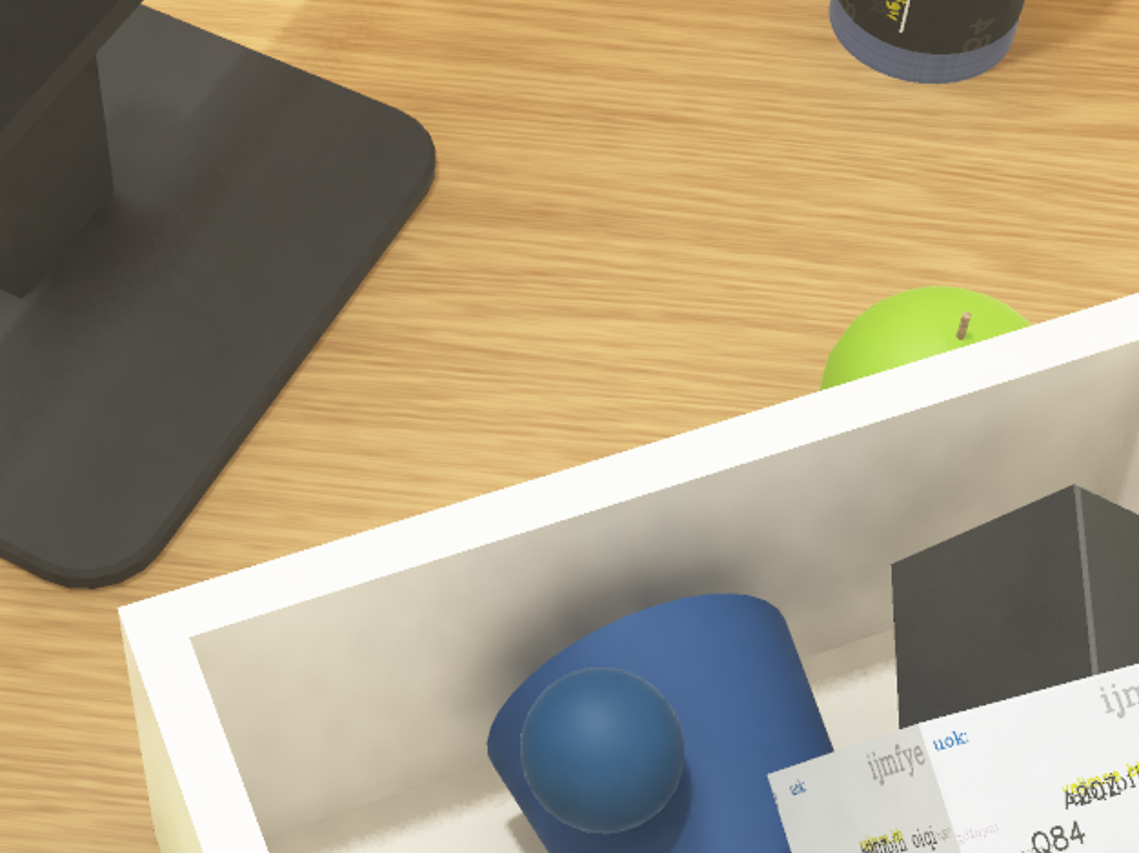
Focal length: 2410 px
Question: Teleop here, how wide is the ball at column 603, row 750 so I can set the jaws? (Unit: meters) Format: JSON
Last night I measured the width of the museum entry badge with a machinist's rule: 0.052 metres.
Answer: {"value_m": 0.039}

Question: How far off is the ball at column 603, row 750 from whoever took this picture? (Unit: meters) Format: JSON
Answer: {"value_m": 0.567}

